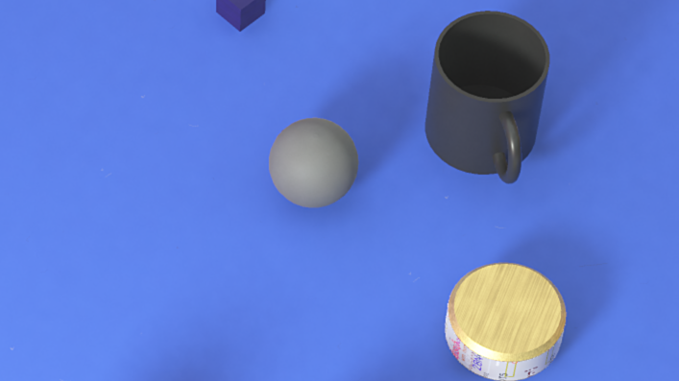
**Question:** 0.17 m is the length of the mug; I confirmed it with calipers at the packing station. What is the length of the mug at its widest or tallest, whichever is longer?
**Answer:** 0.17 m.

